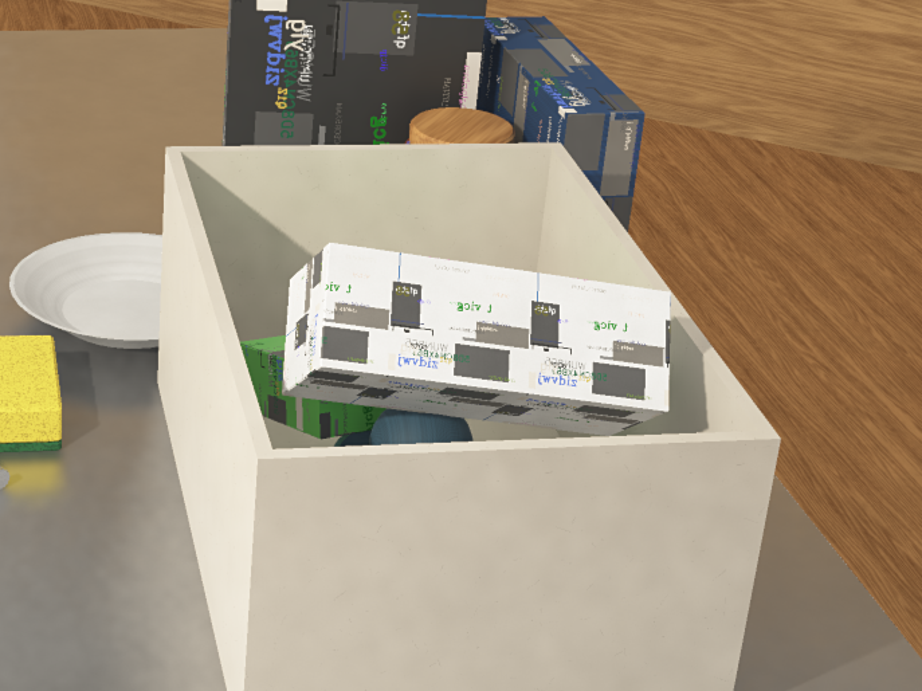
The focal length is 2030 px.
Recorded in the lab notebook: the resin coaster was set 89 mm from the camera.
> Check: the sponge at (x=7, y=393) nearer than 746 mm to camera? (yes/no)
no
